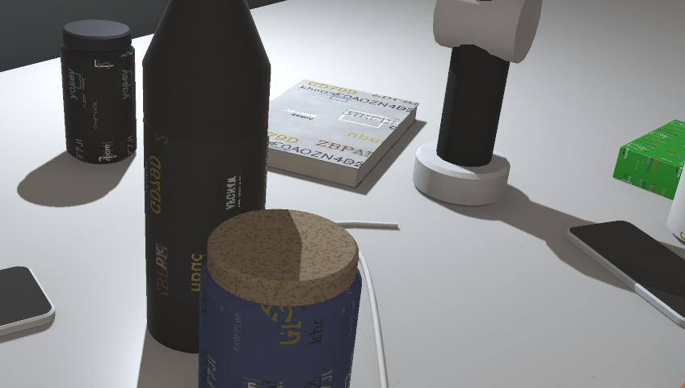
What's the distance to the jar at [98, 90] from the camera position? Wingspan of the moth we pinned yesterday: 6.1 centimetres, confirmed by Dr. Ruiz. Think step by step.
Physical span ≈ 13.5 cm
Opposite edges: (96, 19), (101, 163)
Span in the image = √((101 - 96)² + (163 - 19)²) = 144 px
Focal length ≈ 800 px
Depth = focal length × physical span / span in the image = 800 × 13.5 / 144 = 75.0 cm
